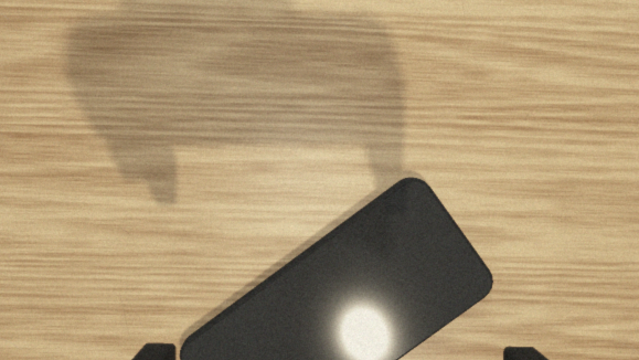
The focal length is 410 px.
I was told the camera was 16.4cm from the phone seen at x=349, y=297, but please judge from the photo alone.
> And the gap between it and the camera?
Roughly 21.7cm
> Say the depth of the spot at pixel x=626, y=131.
Roughly 22.6cm
